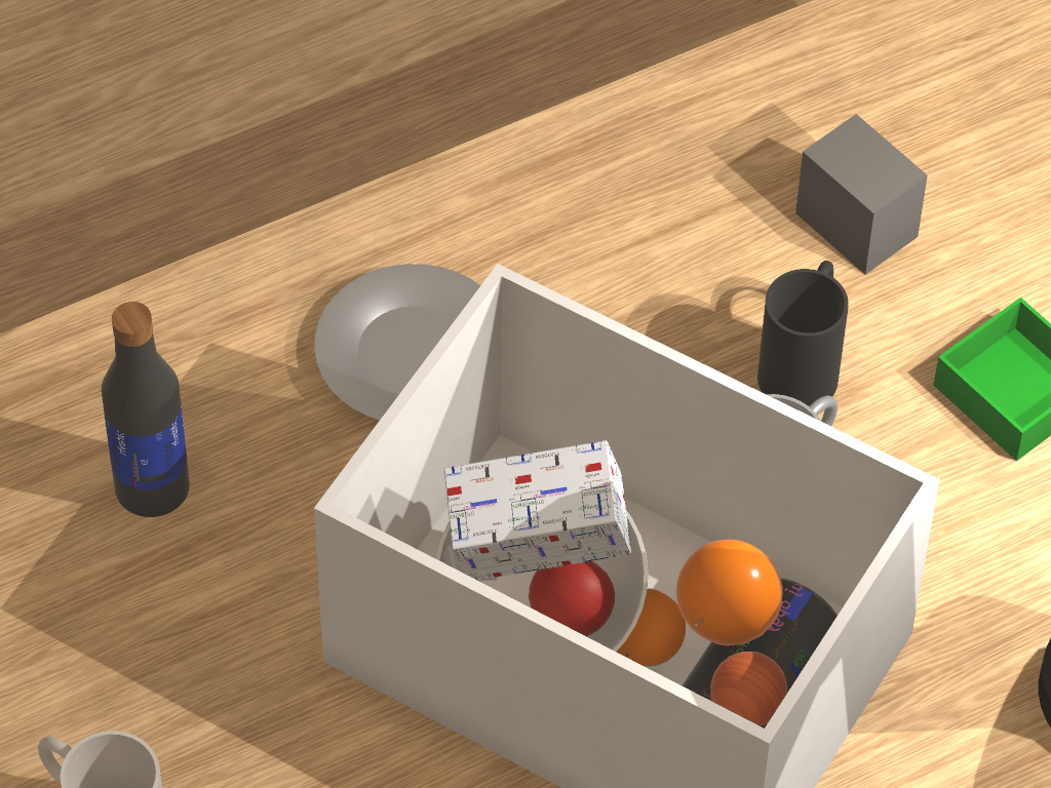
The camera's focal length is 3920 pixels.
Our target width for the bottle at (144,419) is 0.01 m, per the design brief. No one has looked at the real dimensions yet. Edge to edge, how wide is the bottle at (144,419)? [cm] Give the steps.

Distance ≈ 302.1 cm
Edge pixels: (104, 413), (181, 404)
Apparent size = √((181 - 104)² + (413 - 404)²) = 78 px
True size = distance × apparent size / focal length = 302.1 × 78 / 3920 = 6.0 cm
